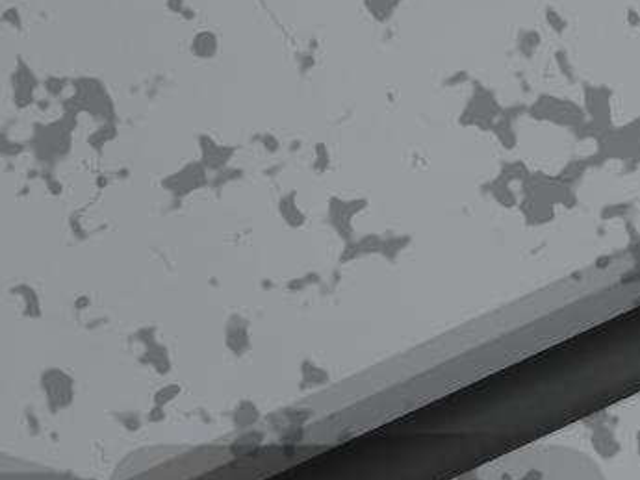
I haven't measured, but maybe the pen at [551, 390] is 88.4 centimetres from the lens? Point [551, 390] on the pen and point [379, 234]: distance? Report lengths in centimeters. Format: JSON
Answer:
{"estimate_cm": 3.2}
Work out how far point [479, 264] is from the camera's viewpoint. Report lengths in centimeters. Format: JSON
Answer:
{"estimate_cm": 11.1}
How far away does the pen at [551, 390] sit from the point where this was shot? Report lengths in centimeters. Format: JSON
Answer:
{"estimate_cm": 10}
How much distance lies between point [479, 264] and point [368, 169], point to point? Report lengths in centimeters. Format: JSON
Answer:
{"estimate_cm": 2.1}
